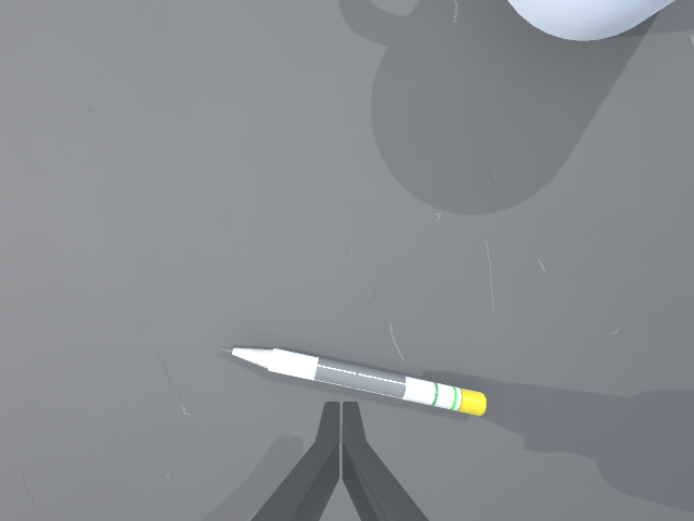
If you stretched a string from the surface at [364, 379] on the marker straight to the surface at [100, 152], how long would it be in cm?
16.7 cm
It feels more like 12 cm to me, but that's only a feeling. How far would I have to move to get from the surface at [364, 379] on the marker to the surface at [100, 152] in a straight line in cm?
16.7 cm
